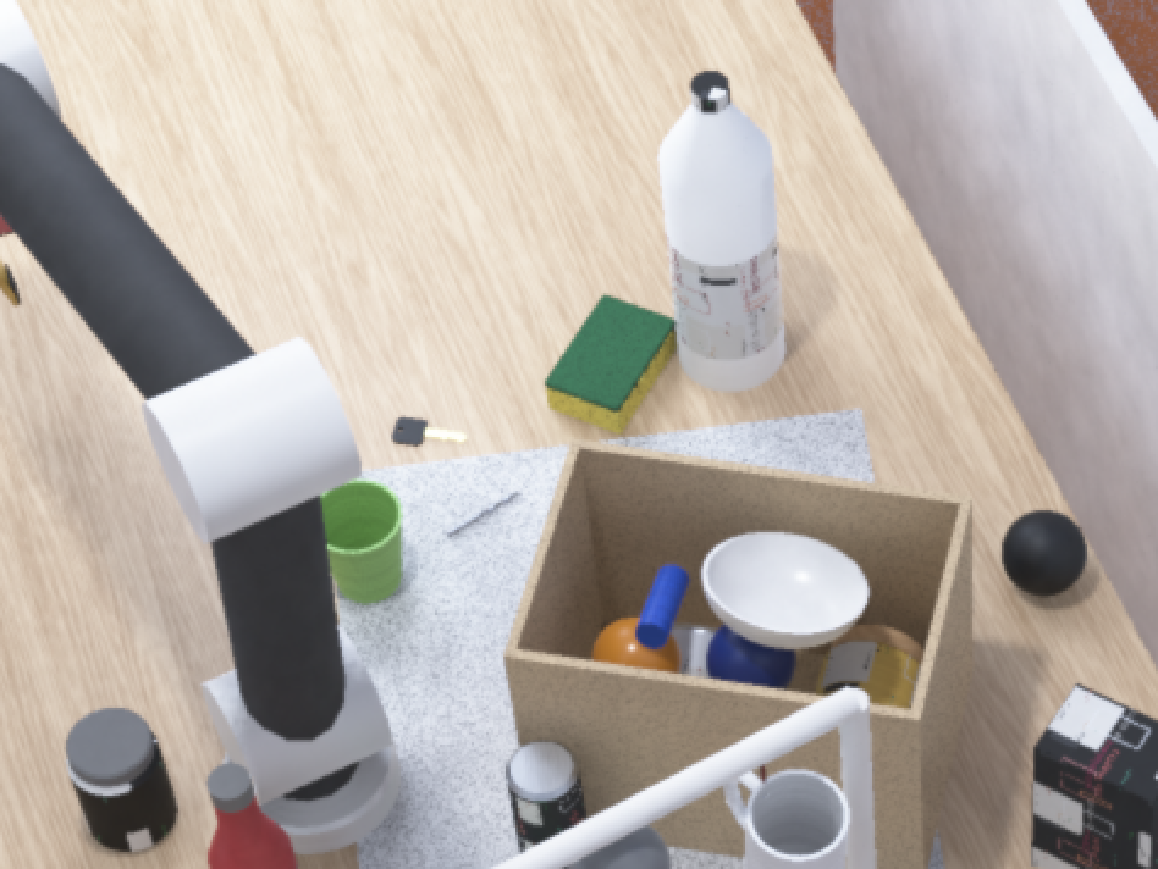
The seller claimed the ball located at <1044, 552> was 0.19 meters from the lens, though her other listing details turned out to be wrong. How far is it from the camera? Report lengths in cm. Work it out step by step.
Physical span ≈ 6.4 cm
Endpoints: (1002, 552), (1085, 552)
Span in the image = 1085 − 1002 = 83 px
Focal length ≈ 3820 px
Distance from the camera = focal length × physical span ÷ span in the image = 3820 × 6.4 ÷ 83 = 294.6 cm
